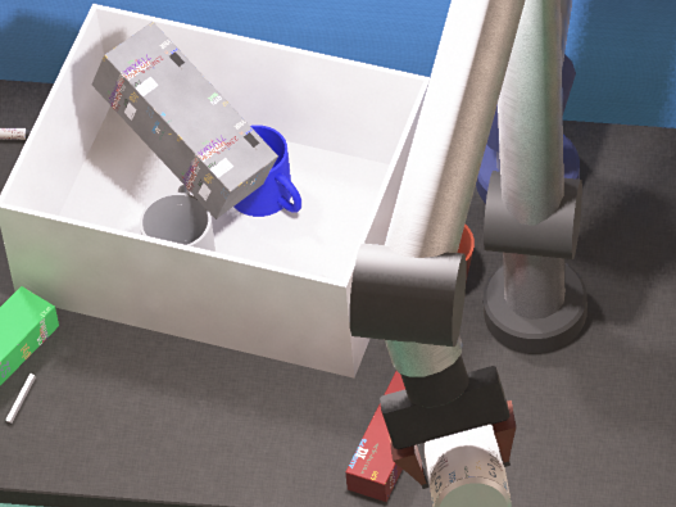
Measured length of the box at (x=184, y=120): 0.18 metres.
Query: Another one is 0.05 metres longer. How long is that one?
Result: 0.23 metres
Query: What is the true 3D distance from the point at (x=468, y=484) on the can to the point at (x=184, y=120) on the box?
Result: 0.6 metres
